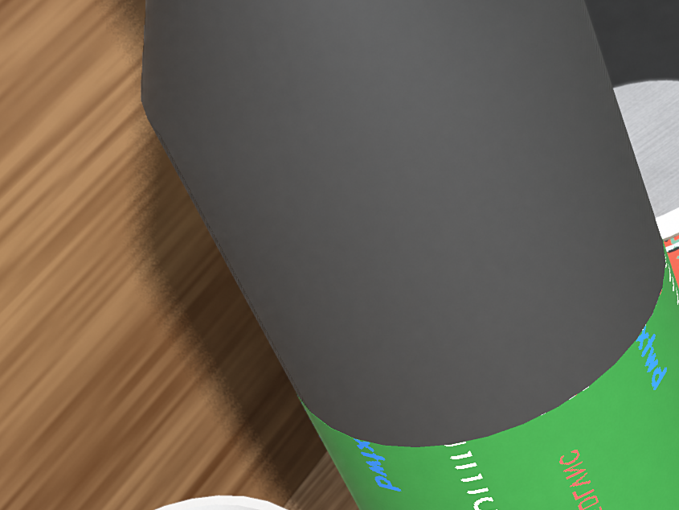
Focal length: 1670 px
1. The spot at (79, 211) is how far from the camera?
0.484 metres.
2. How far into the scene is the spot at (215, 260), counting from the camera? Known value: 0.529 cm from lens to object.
I think there's been a mix-up: it looks like 0.529 metres, not 0.529 cm.
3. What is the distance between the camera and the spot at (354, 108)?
0.29 metres.
